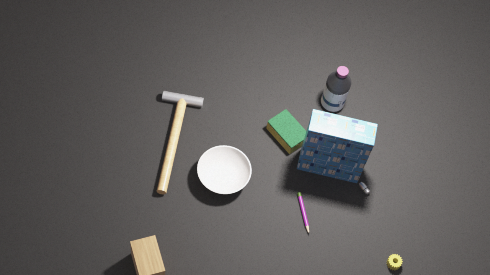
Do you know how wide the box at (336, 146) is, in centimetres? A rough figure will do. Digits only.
17
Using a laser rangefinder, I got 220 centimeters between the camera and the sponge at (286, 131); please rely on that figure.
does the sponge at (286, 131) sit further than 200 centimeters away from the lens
Yep
